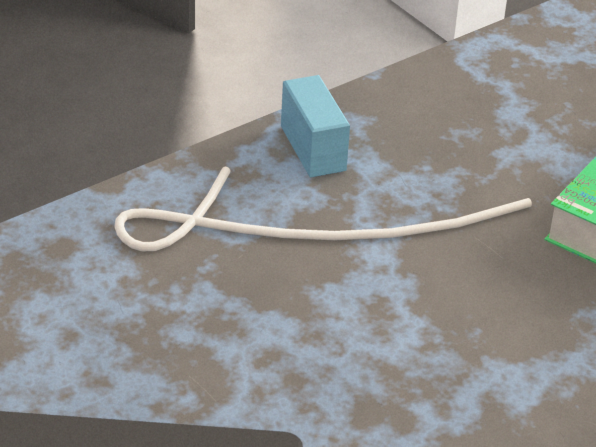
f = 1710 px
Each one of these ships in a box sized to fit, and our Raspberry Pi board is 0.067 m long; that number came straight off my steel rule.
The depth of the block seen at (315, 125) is 0.91 m.
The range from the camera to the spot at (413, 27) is 2.46 m.
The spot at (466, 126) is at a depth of 0.97 m.
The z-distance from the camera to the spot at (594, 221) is 0.87 m.
